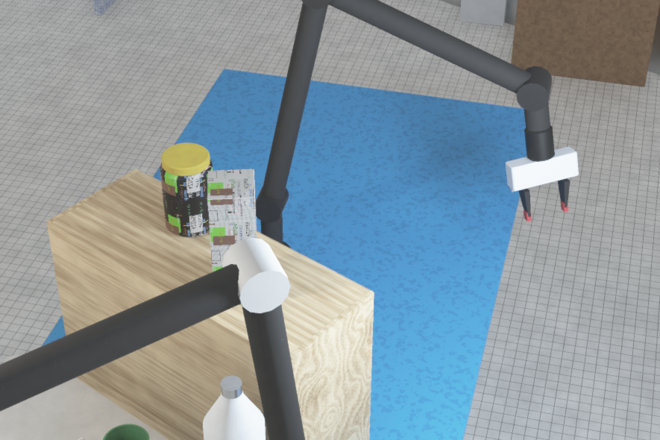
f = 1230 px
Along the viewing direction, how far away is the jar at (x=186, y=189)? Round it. approx. 1.9 m
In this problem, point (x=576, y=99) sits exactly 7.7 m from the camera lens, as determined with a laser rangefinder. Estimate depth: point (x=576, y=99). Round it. 7.7 m
